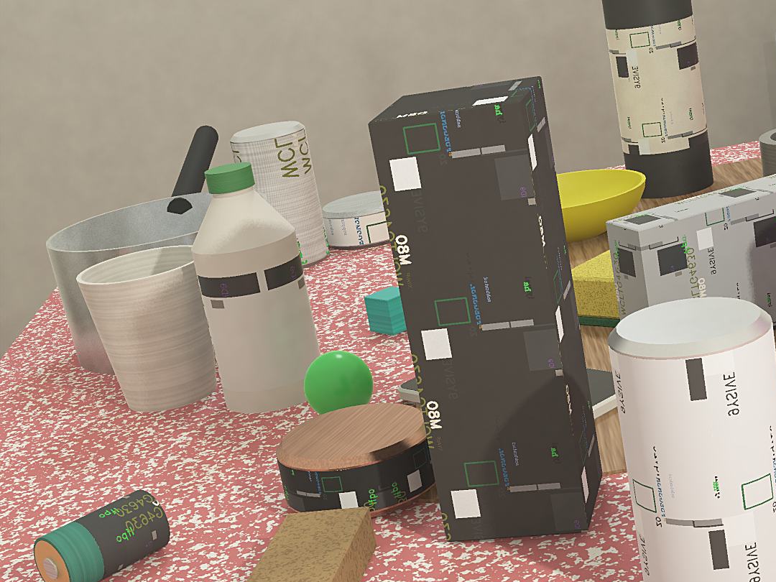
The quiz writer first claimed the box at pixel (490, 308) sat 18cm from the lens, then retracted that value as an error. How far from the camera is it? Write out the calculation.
Physical size ≈ 21.5 cm
Edge pixels: (452, 88), (522, 536)
Size in the image = √((522 − 452)² + (536 − 88)²) = 453 px
Focal length ≈ 1540 px
Distance from the camera = focal length × physical size / size in the image = 1540 × 21.5 / 453 = 73.1 cm
